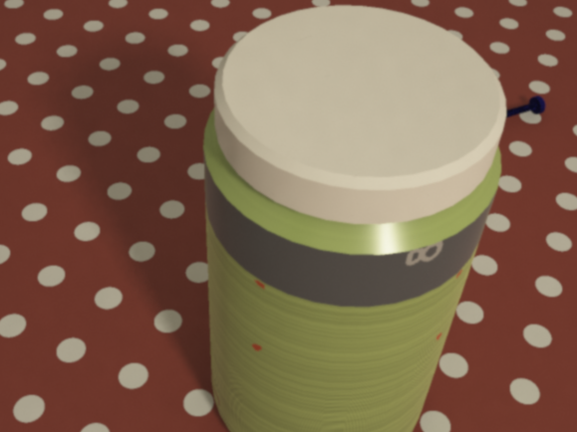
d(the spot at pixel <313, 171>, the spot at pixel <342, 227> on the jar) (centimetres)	1.7
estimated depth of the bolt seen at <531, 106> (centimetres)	41
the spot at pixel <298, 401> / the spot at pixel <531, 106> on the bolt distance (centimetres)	24.2
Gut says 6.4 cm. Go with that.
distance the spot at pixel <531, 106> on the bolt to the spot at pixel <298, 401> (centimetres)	24.2
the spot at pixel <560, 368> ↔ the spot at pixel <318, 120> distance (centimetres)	17.9
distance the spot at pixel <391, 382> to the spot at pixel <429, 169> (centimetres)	8.1
